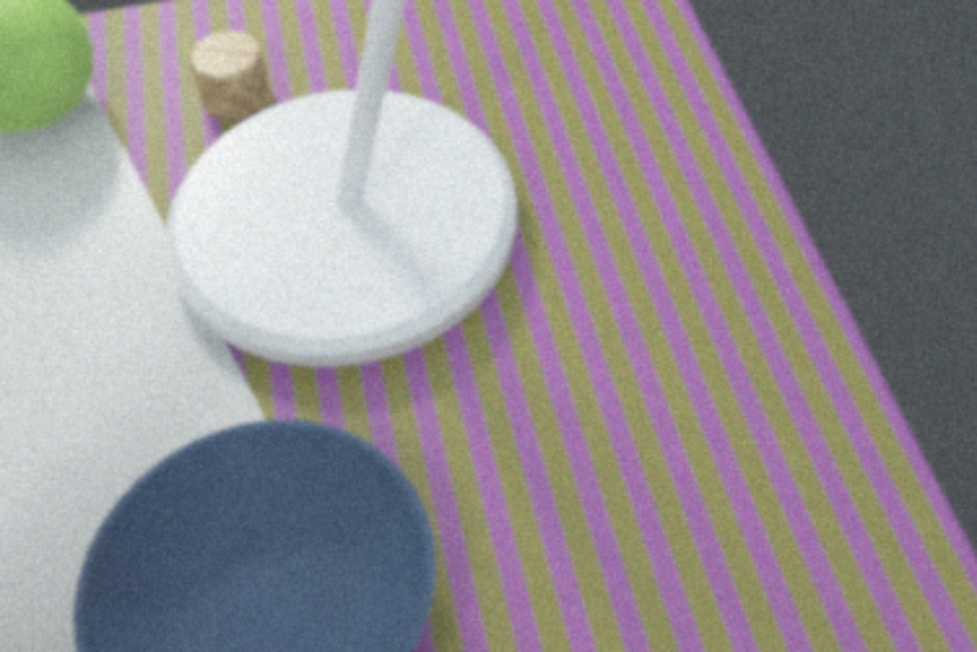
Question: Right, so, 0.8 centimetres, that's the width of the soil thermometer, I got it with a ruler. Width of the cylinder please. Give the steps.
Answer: Distance from the camera ≈ 58.9 cm
Edge pixels: (198, 84), (264, 68)
Apparent span = √((264 - 198)² + (84 - 68)²) = 68 px
Focal length ≈ 1230 px
Real span = distance from the camera × apparent span / focal length = 58.9 × 68 / 1230 = 3.3 cm
